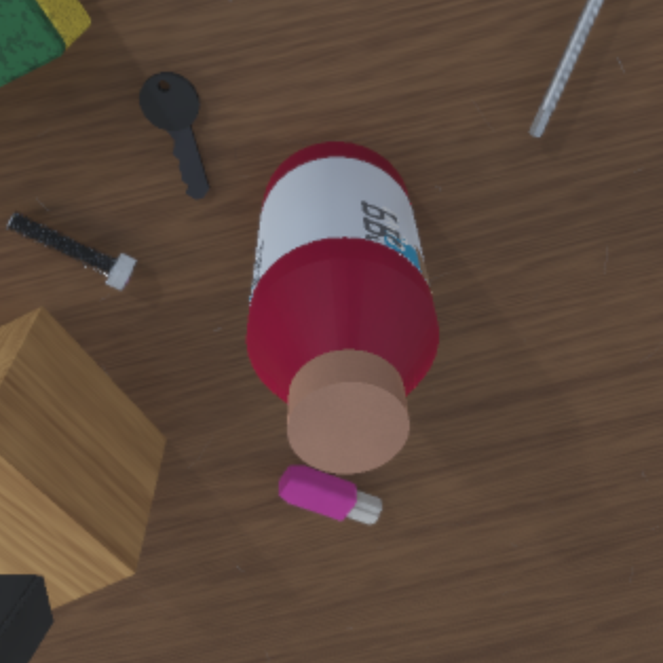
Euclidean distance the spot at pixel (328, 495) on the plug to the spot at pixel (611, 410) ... 137mm
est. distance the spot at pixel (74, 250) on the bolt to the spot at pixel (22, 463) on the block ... 76mm
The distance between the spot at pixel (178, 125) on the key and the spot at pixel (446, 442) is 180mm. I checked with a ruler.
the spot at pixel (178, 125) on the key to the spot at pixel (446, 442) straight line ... 180mm
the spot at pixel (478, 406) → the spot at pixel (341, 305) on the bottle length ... 162mm
